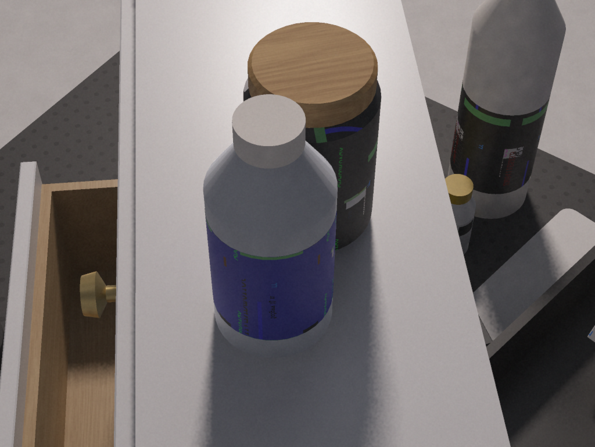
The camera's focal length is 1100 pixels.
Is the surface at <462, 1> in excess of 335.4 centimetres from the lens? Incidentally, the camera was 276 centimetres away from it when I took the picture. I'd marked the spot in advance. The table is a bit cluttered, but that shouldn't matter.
no
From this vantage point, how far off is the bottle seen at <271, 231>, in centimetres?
The depth is 45.7 centimetres.
